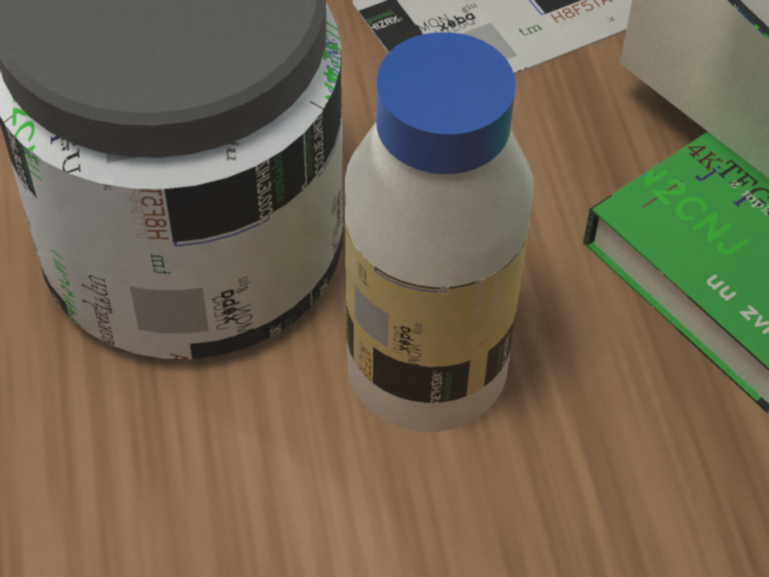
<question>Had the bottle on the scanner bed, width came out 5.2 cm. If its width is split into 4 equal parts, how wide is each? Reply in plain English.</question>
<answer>Going by the figure you gave, it's 1.3 cm.</answer>
